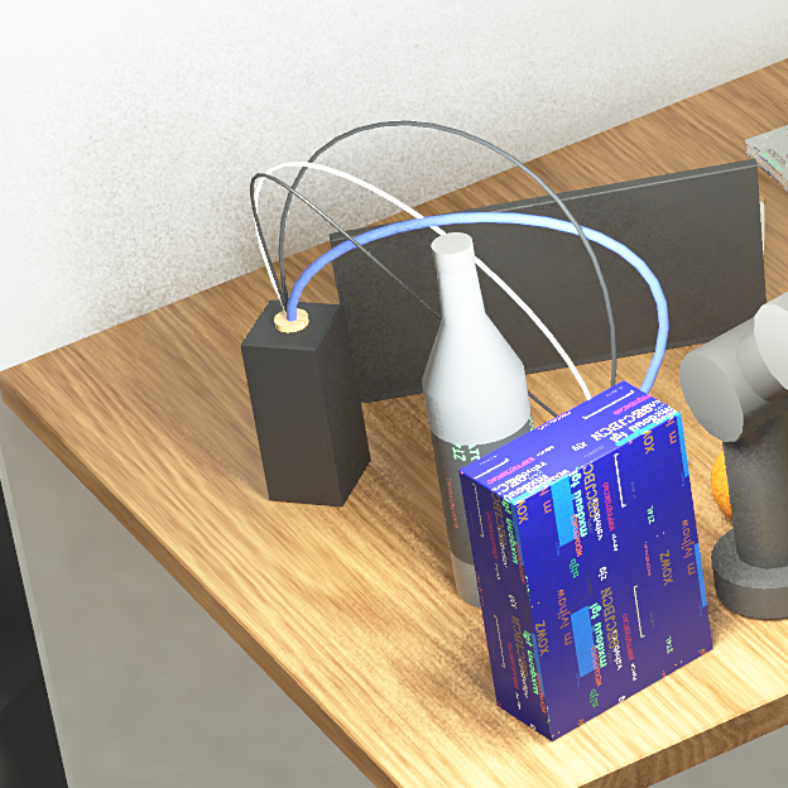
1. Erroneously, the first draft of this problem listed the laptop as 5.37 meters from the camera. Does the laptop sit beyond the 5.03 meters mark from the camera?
No.
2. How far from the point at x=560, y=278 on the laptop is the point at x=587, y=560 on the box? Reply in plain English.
The 3D distance between the point at x=587, y=560 on the box and the point at x=560, y=278 on the laptop comes to 0.43 meters.
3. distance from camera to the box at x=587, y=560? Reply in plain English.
In camera coordinates, the box at x=587, y=560 has a depth of 3.94 meters.
